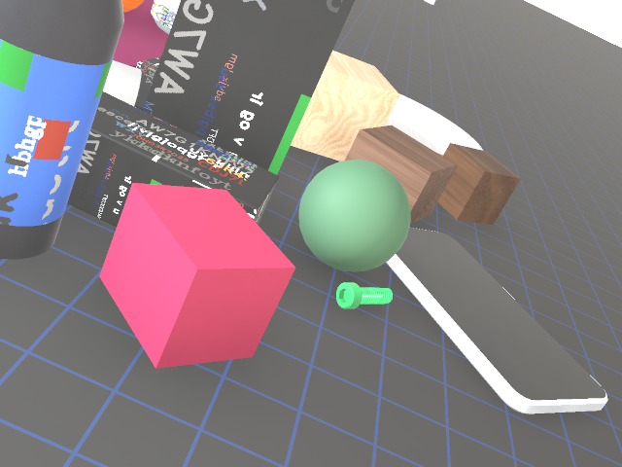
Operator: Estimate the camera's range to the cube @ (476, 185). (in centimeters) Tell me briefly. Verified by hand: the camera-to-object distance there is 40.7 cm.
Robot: 40.7 cm, as you mentioned.
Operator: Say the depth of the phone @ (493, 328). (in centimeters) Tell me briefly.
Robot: 30 cm.
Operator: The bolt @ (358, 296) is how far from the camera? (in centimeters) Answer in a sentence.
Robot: The depth is 27.3 cm.
